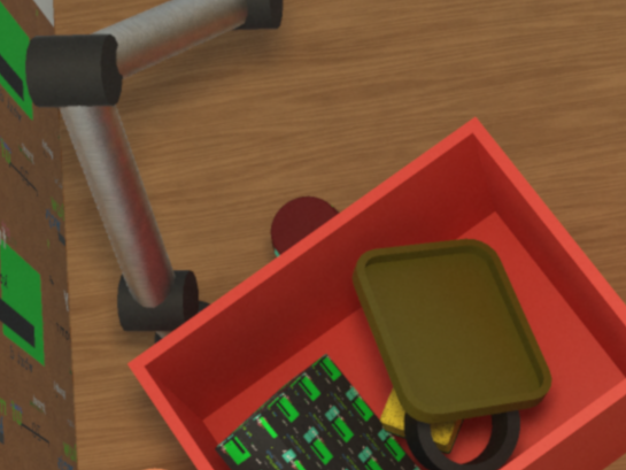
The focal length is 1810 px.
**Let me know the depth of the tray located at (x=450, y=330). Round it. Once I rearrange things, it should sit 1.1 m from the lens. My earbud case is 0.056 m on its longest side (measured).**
1.7 m, roughly.

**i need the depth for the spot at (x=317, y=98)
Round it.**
I'd say 2 m.

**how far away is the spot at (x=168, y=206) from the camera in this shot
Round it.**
2 m, roughly.

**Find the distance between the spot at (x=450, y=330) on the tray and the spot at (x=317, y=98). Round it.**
Approximately 0.4 m.

